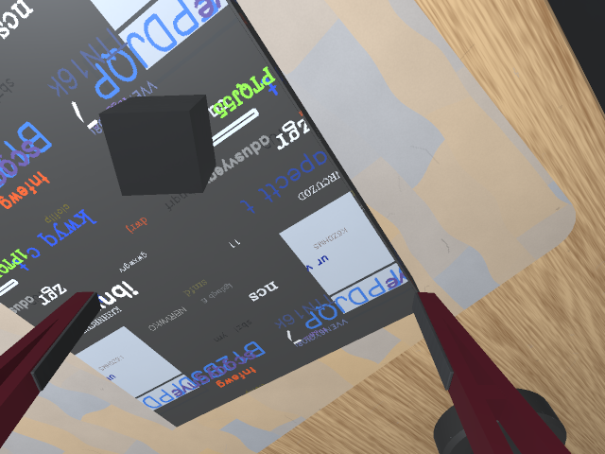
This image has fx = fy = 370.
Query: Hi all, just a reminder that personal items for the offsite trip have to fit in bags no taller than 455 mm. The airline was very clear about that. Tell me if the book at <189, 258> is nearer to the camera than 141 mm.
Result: Nope.
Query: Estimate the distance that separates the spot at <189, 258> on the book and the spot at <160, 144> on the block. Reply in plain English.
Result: A string stretched from the spot at <189, 258> on the book to the spot at <160, 144> on the block would measure 68 mm.
